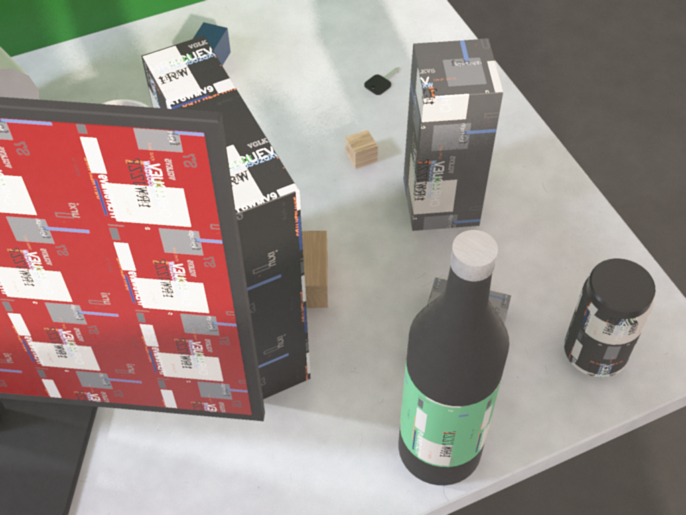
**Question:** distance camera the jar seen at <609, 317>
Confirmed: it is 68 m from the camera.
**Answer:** It looks closer to 0.851 m, so I'd double-check that 68 m.

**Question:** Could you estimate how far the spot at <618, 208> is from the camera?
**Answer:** Its depth is about 1.926 m.

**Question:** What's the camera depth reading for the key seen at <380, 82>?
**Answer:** It's 1.162 m away.

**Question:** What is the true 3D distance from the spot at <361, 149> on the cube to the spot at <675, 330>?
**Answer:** It's about 0.377 m.

